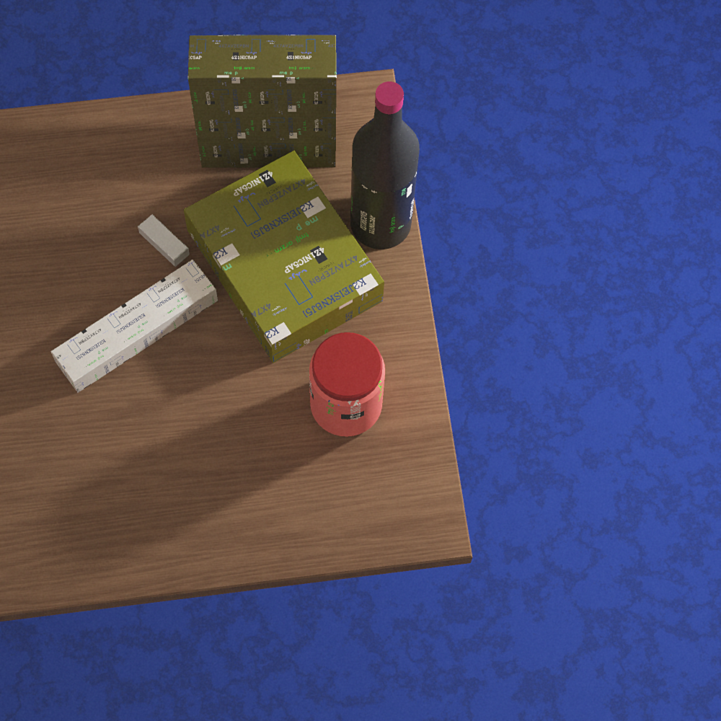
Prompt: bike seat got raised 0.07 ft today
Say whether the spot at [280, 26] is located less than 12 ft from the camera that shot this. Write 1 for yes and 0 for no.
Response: 1

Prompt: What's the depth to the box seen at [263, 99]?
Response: Approximately 6 ft

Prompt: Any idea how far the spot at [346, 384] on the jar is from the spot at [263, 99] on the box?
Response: Approximately 1 ft

